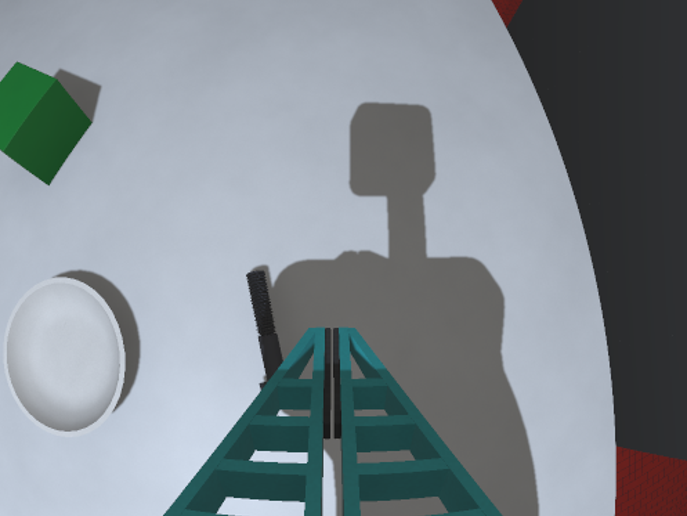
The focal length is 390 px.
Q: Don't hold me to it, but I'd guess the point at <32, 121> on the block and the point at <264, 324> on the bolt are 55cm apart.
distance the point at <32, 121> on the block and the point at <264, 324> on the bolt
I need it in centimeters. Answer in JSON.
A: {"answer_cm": 17.5}
